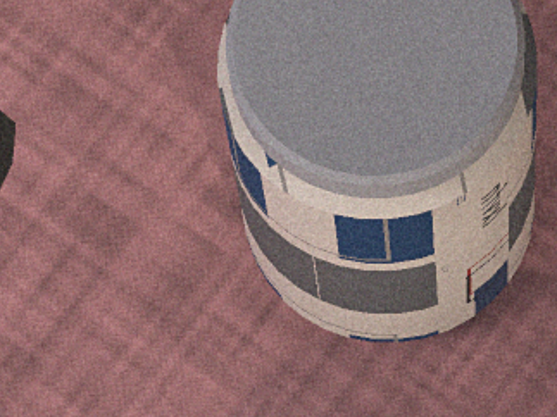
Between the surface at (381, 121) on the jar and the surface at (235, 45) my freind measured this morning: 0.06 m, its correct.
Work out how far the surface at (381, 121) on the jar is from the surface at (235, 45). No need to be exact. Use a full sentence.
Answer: Measured in 3D, the distance from the surface at (381, 121) on the jar to the surface at (235, 45) is 0.06 m.
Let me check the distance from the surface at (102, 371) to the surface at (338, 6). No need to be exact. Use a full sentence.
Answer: A string stretched from the surface at (102, 371) to the surface at (338, 6) would measure 0.23 m.
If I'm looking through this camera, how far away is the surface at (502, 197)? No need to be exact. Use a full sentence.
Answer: The surface at (502, 197) sits 1.59 m from the camera.
